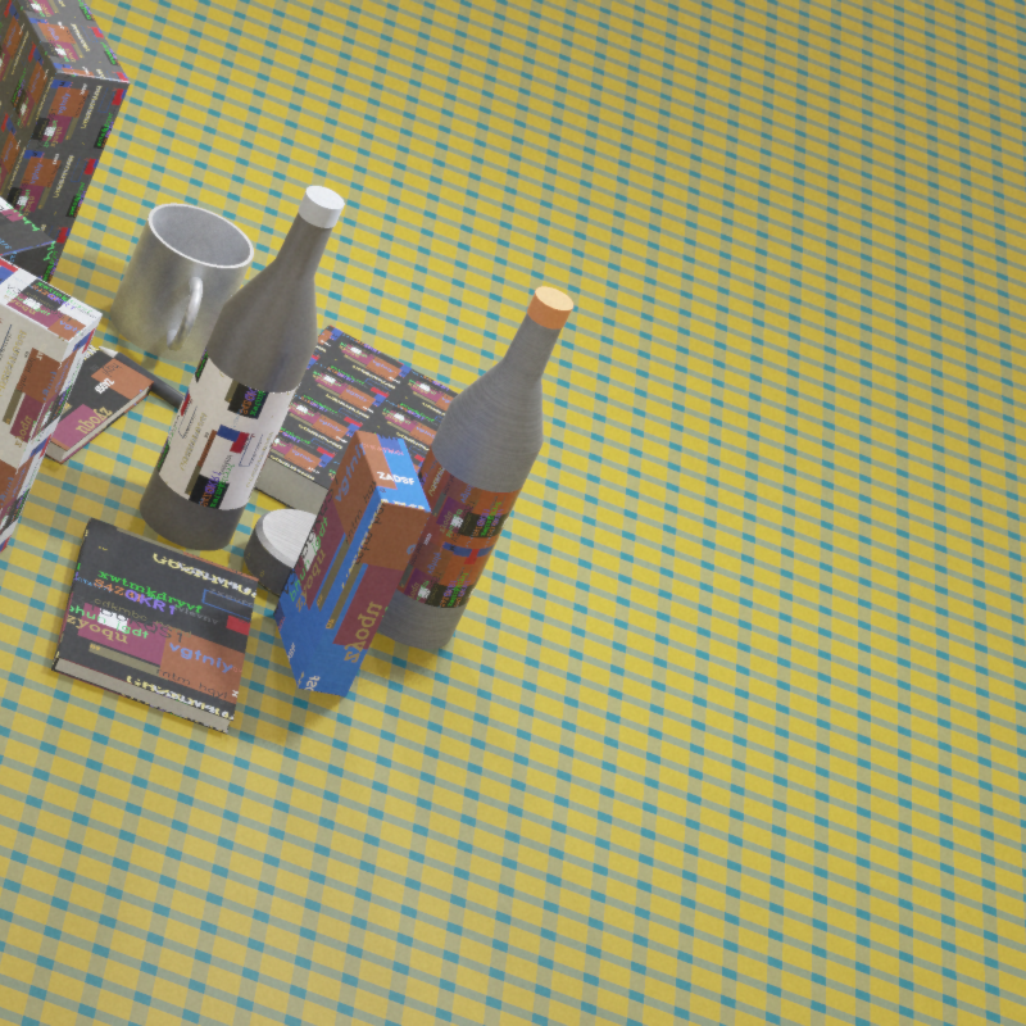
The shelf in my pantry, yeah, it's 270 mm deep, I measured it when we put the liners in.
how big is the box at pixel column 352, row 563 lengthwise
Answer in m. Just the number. 0.19
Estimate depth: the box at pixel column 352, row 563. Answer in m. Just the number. 3.69
